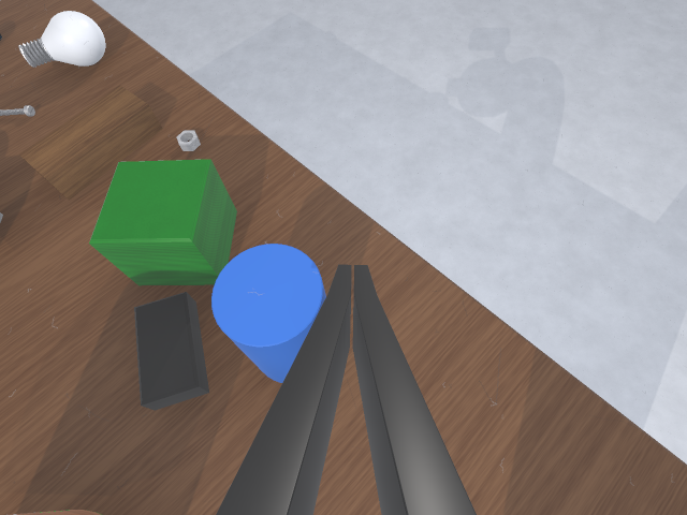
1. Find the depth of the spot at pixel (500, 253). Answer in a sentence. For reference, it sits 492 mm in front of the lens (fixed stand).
The distance from the camera to the spot at pixel (500, 253) is 492 mm.
